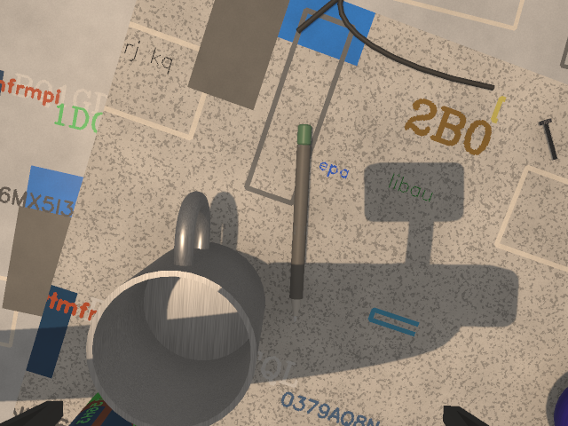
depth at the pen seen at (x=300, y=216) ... 11 in.
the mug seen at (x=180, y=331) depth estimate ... 12 in.
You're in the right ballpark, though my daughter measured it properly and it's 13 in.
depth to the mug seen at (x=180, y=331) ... 13 in.
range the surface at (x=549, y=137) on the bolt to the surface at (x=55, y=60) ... 14 in.
